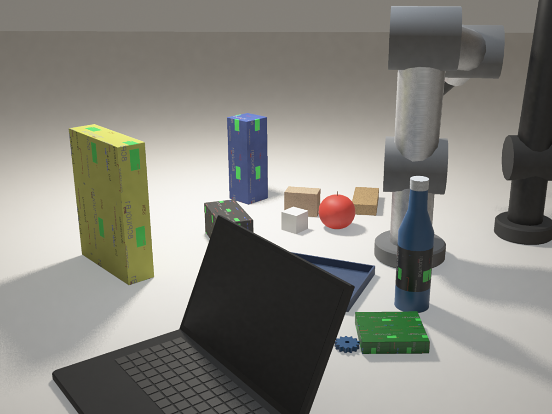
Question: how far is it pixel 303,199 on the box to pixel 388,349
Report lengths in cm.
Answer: 62.2 centimetres

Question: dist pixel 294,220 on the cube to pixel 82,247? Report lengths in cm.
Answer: 45.2 centimetres

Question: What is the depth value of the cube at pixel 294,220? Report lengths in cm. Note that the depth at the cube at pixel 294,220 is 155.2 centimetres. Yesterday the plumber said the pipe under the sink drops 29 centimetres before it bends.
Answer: 155.2 centimetres

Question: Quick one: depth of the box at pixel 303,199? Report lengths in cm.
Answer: 165.1 centimetres

